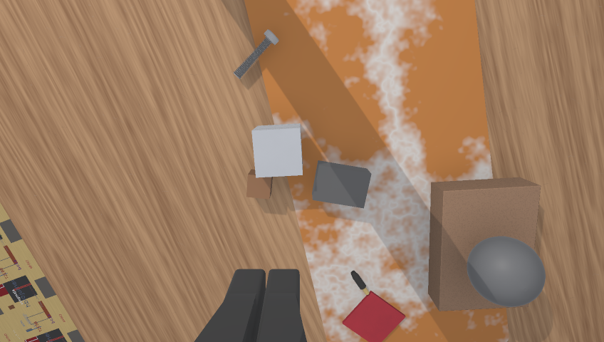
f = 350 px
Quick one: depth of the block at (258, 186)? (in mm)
approx. 370 mm
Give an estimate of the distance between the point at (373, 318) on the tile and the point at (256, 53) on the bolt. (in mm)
approx. 340 mm
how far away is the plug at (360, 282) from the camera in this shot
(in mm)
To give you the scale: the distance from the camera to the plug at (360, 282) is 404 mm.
404 mm
